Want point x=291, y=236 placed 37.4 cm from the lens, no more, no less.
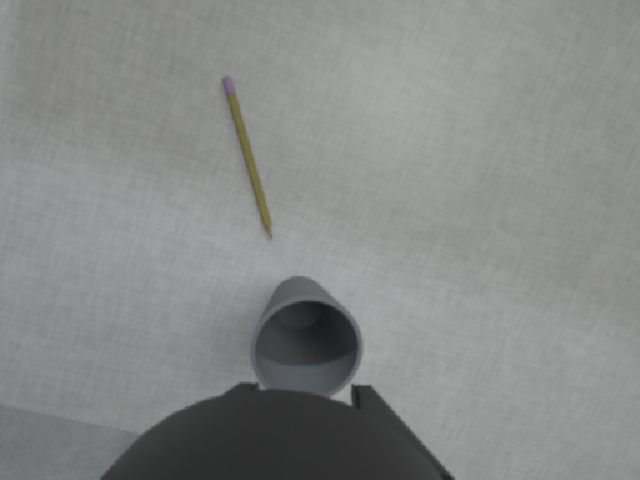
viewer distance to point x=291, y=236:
30.2 cm
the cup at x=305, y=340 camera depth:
29 cm
